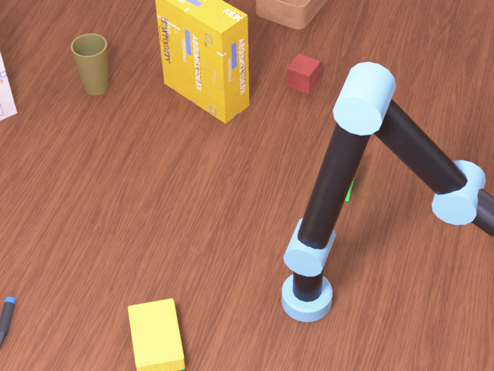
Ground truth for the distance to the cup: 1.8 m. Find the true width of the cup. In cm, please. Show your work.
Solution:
Distance from the camera = 180.0 cm (your figure)
Edges: (77, 65), (107, 63)
Apparent span = √((107 - 77)² + (65 - 63)²) = 30 px
Focal length ≈ 940 px
True span = distance from the camera × apparent span / focal length = 180.0 × 30 / 940 = 5.7 cm
